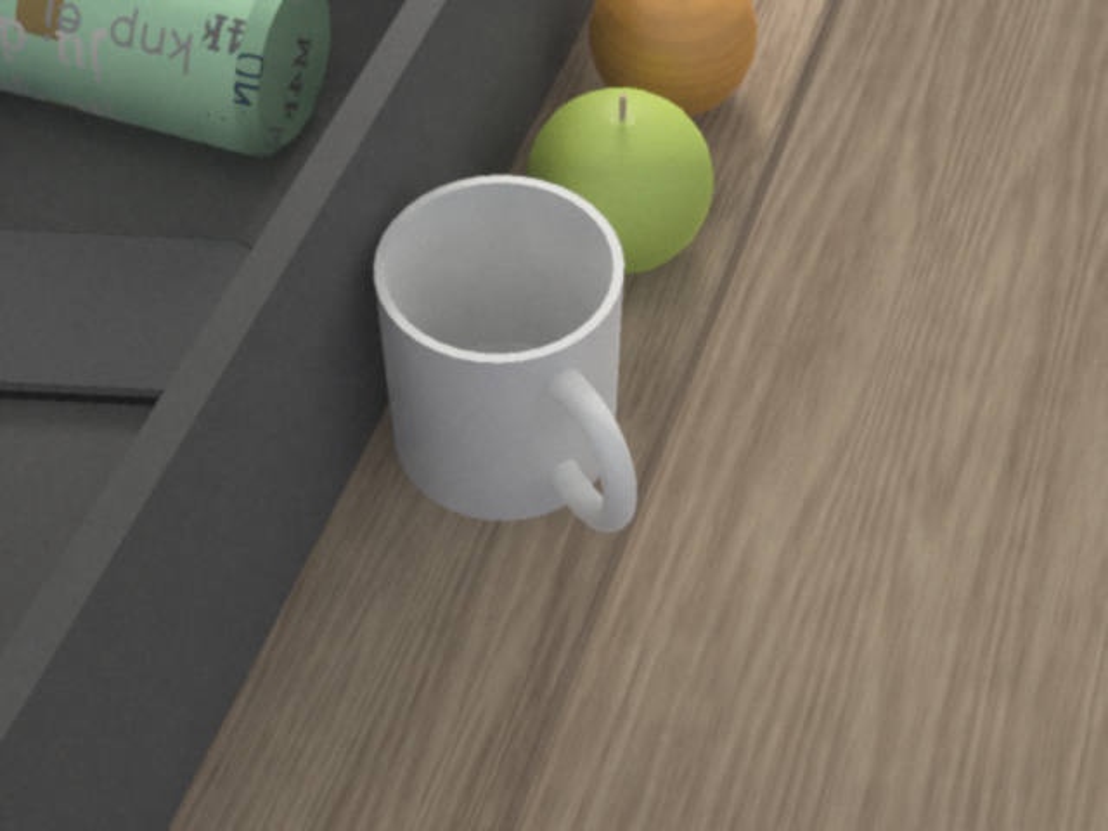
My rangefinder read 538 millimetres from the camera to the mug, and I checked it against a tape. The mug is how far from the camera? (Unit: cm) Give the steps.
Depth = 53.8 cm, as given
Answer: 53.8 cm
